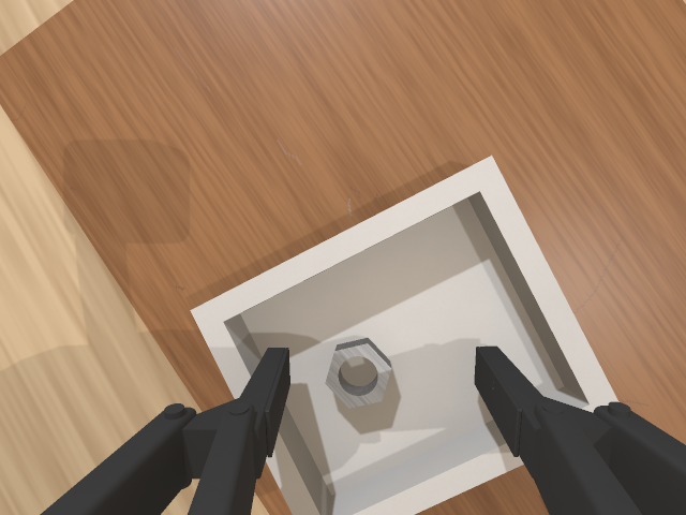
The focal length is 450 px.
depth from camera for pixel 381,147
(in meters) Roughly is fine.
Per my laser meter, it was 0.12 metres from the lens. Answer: The camera is 0.12 metres from pixel 381,147.
